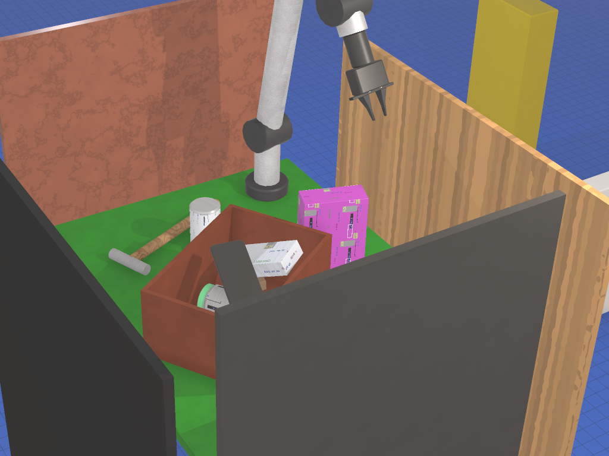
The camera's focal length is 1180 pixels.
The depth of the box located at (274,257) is 256 centimetres.
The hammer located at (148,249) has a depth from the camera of 281 centimetres.
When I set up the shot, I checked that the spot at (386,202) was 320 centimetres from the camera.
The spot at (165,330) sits 247 centimetres from the camera.
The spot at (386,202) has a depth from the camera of 320 centimetres.
